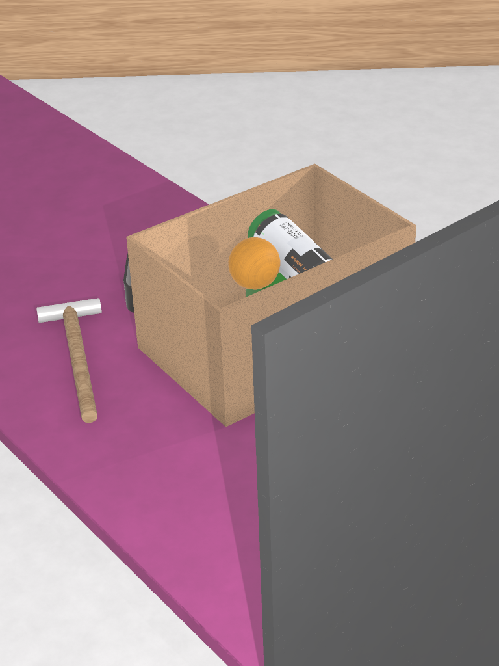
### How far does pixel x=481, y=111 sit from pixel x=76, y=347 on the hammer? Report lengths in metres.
2.8 m.

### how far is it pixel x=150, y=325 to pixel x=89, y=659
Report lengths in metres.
0.89 m.

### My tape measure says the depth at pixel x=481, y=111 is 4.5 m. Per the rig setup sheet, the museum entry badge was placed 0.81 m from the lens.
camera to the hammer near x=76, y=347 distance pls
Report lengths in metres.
2.07 m.

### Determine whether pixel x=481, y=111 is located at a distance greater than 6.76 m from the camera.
No.

